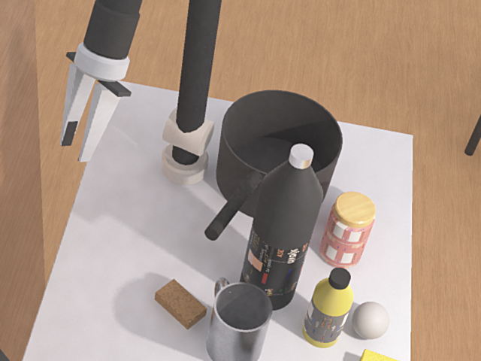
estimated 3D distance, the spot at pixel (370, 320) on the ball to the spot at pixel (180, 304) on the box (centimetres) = 28
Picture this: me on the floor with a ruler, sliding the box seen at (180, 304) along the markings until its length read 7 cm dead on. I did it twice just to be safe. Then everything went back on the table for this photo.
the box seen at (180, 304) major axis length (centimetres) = 7
